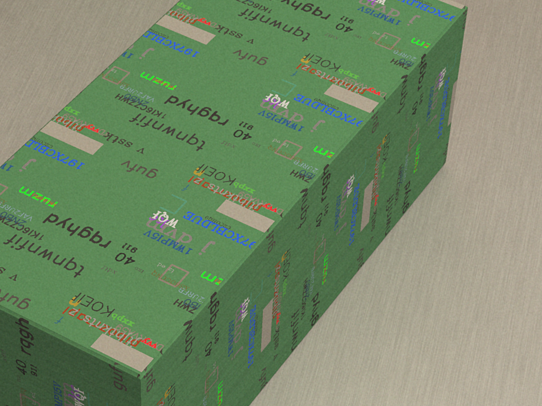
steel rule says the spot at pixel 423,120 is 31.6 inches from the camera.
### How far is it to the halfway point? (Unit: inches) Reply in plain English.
It works out to 15.8 inches.

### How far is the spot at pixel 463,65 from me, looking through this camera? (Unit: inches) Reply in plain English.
Depth: 35.9 inches.

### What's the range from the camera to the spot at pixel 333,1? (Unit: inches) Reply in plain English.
It's 31.2 inches away.

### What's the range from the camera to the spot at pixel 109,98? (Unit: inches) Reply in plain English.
The camera is 29.1 inches from the spot at pixel 109,98.

